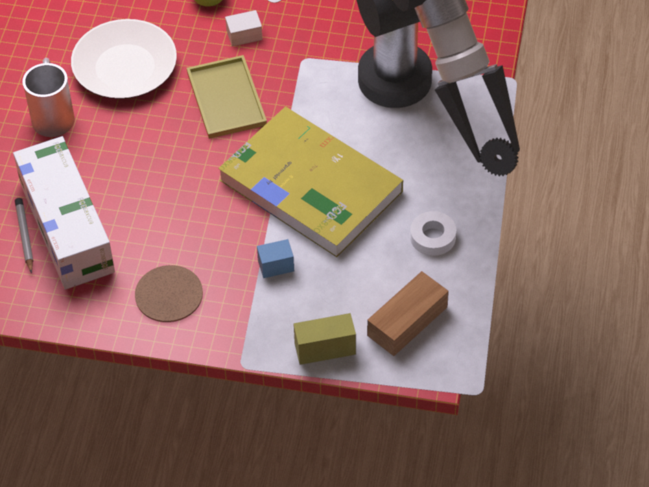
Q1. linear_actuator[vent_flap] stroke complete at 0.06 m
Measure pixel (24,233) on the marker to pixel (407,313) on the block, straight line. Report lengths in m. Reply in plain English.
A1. About 0.57 m, straight-line.

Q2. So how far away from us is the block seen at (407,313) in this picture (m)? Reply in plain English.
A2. 2.59 m or so.

